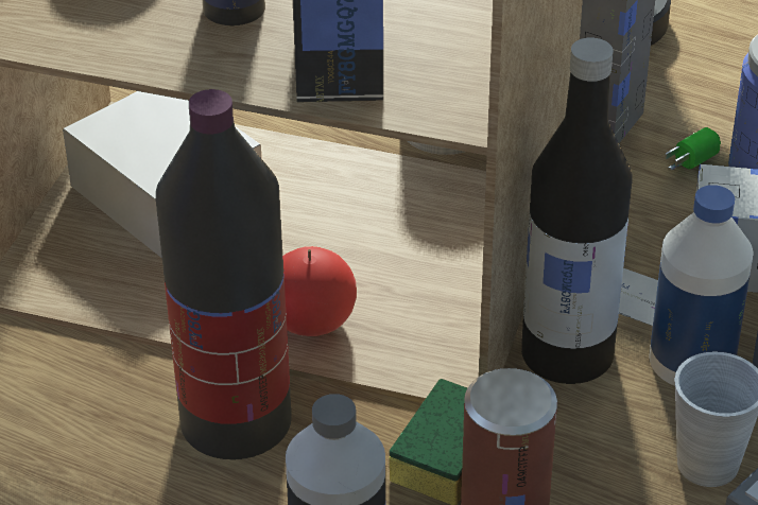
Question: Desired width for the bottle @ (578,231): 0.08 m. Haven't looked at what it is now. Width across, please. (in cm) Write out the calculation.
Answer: Depth ≈ 144.4 cm
Endpoints: (530, 206), (628, 215)
Size in the image = sqrt((628 - 530)^2 + (215 - 206)^2) = 98 px
Focal length ≈ 1910 px
True size = depth * size in the image / focal length = 144.4 * 98 / 1910 = 7.4 cm
